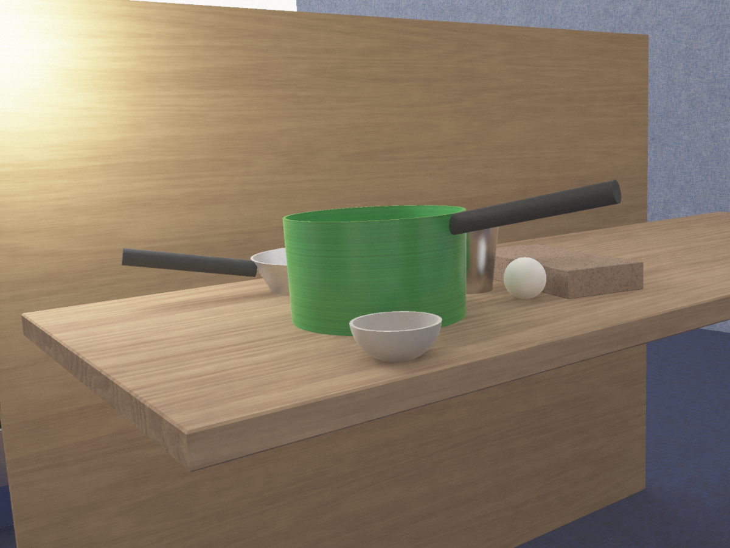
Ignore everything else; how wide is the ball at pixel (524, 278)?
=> around 4.8 cm
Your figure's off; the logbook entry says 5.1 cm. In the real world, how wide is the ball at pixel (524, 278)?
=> 5.1 cm
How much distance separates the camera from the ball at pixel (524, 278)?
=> around 95.2 cm
